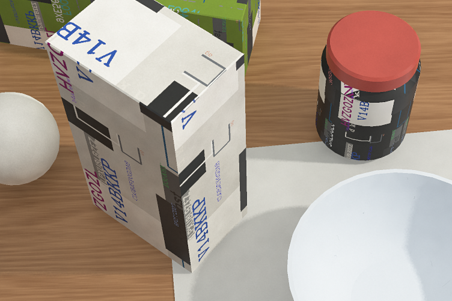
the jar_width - 7 cm
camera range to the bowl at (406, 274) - 62 cm
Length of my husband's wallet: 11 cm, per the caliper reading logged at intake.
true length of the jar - 11 cm
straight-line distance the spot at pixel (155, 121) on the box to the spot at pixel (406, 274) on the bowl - 23 cm
